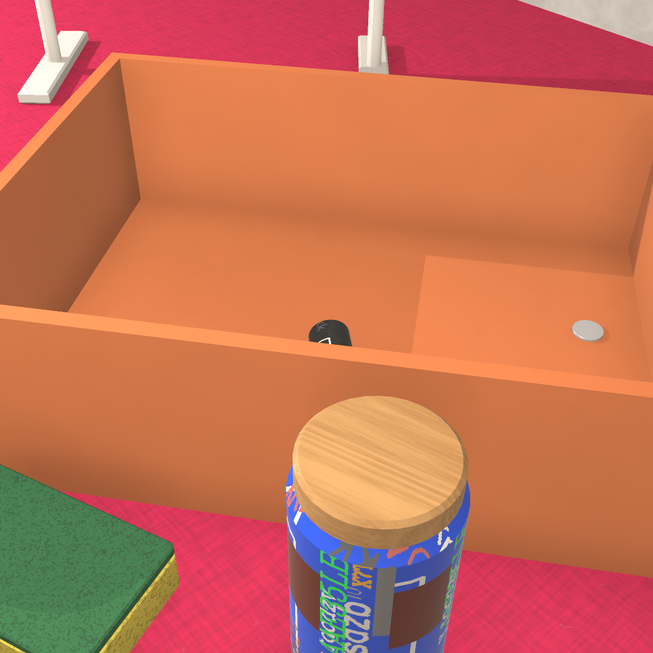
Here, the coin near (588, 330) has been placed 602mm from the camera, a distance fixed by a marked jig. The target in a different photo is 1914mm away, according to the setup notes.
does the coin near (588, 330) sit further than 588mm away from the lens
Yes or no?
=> Yes
